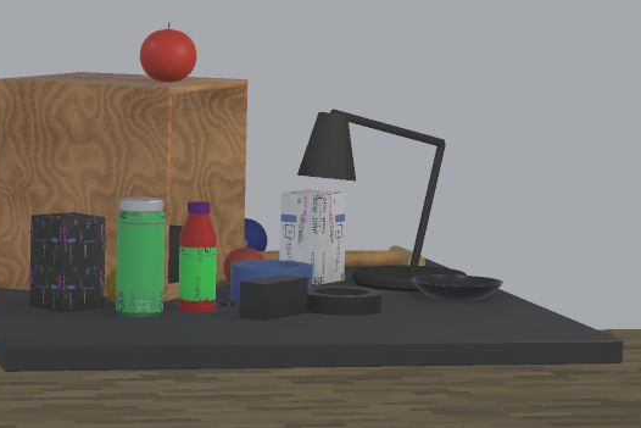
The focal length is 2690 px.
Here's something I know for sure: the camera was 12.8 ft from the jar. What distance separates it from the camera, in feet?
12.8
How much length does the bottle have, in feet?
0.5
